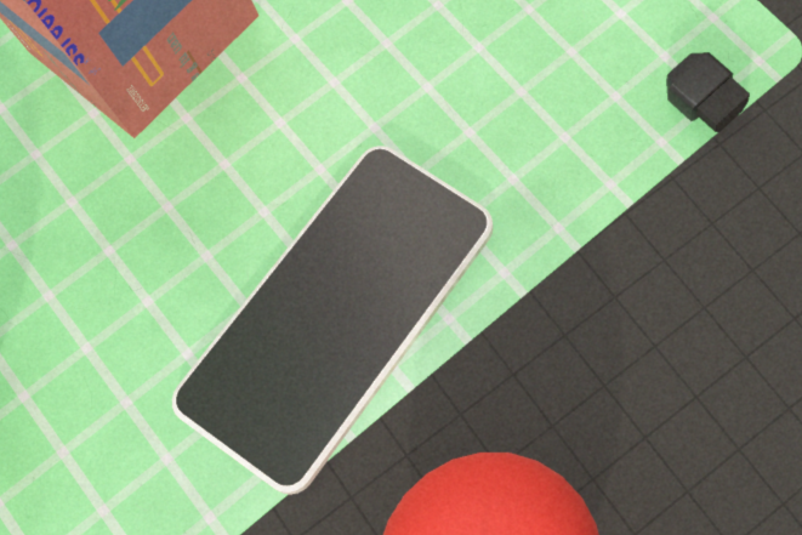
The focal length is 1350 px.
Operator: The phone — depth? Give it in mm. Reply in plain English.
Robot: Looks like 556 mm.
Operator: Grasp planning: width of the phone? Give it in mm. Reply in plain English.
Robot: About 68 mm.
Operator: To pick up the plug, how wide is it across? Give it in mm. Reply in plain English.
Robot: Looks like 35 mm.
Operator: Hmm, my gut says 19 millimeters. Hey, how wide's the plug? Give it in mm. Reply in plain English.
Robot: 35 mm wide.
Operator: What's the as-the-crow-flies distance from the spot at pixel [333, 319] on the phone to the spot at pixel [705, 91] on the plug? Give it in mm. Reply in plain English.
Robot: Around 186 mm, point to point.
